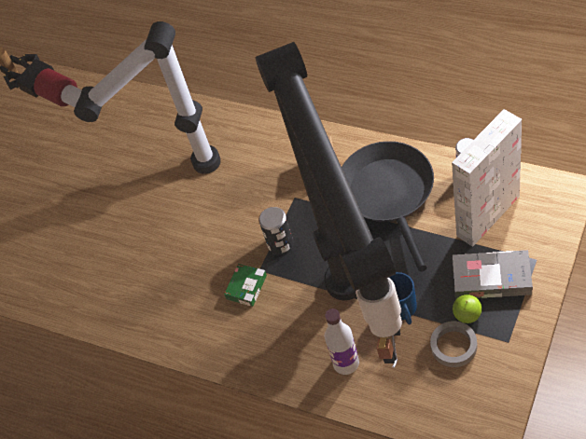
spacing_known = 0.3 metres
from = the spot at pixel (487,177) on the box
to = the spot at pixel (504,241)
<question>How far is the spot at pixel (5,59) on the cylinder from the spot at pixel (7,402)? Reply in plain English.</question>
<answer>It comes to 1.87 metres.</answer>
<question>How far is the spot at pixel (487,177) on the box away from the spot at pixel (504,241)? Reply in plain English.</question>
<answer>I get 0.3 metres.</answer>
